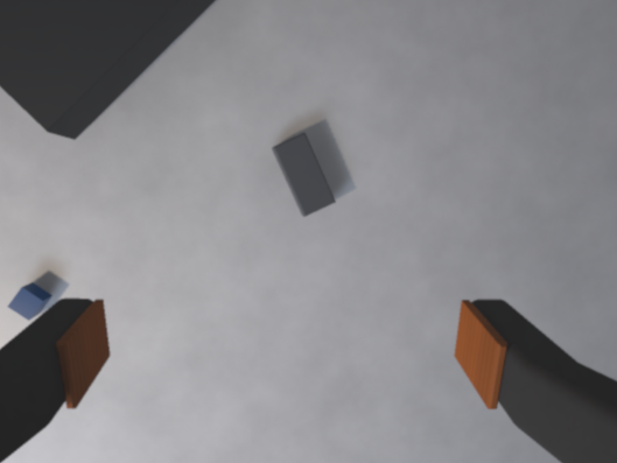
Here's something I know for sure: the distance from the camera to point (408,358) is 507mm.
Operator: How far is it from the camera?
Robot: 507mm
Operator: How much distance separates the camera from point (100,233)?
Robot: 451mm
